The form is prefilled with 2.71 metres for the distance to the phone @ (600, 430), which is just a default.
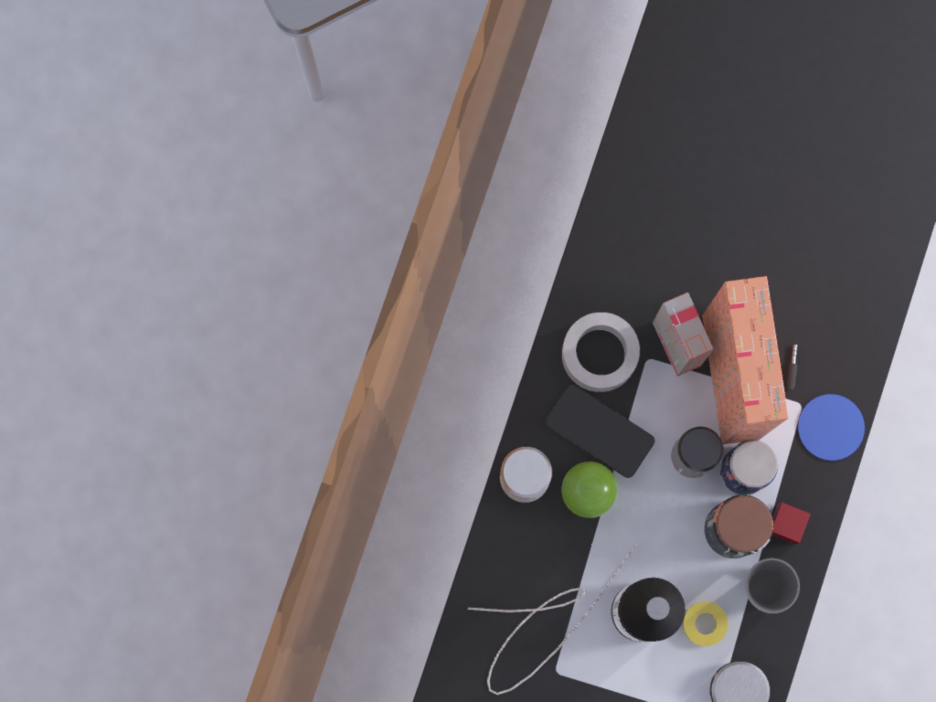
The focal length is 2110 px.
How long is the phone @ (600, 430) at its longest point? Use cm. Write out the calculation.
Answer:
Distance: about 316.8 cm
Opposite edges: (556, 402), (643, 459)
Apparent size = sqrt((643 - 556)^2 + (459 - 402)^2) = 104 px
True size = distance * apparent size / focal length = 316.8 * 104 / 2110 = 15.6 cm
